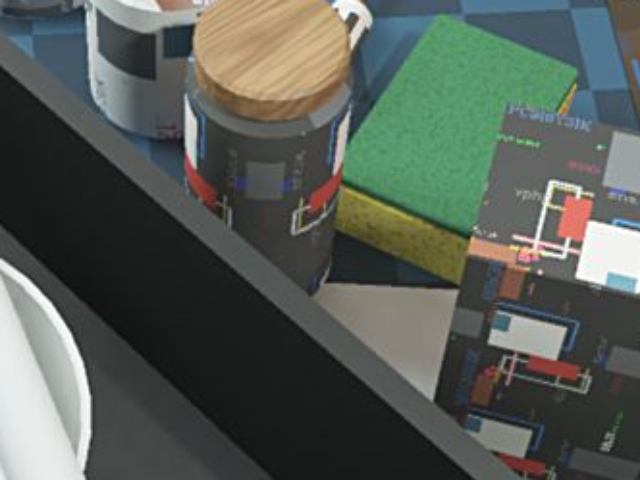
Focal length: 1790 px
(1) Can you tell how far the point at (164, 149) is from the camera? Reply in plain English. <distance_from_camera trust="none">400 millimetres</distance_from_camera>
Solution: 820 millimetres from the camera.
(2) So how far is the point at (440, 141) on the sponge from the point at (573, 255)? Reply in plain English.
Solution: 204 millimetres
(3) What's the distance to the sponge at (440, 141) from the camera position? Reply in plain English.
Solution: Around 782 millimetres.
